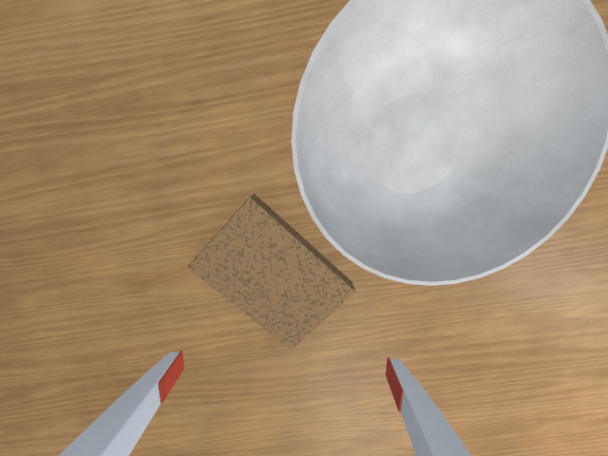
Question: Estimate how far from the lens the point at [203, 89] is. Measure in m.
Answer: 0.212

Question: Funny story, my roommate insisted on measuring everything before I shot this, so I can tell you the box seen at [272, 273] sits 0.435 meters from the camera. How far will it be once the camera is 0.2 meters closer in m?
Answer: 0.235

